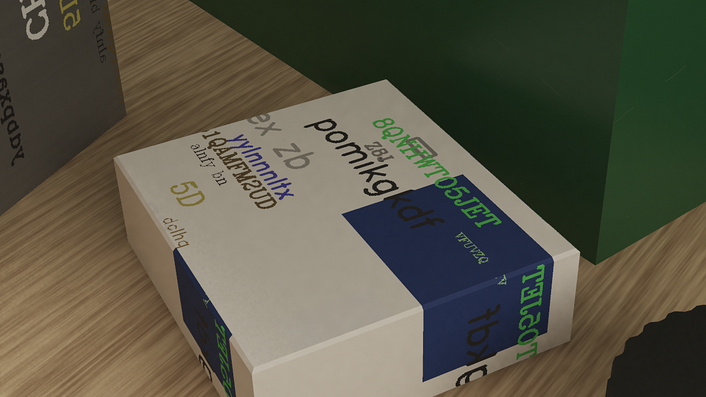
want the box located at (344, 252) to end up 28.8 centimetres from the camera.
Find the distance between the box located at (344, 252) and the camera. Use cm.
24.3 centimetres
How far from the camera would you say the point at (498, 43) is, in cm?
27.7 centimetres
